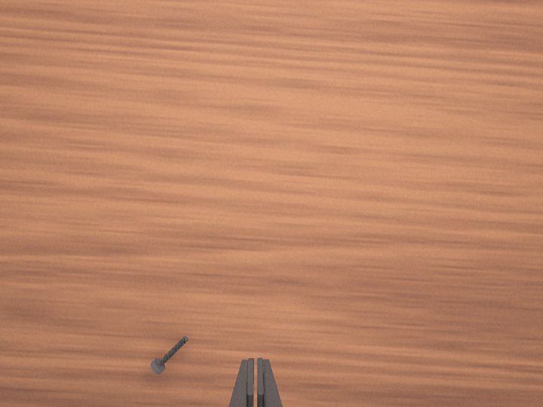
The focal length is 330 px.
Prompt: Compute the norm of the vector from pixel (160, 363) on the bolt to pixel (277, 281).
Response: 9.4 cm.

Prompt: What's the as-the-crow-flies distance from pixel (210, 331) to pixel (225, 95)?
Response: 16.2 cm.

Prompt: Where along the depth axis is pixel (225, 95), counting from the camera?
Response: 22.5 cm.

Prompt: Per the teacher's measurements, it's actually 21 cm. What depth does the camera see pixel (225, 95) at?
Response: 21 cm.

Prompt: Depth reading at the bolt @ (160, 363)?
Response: 20.2 cm.

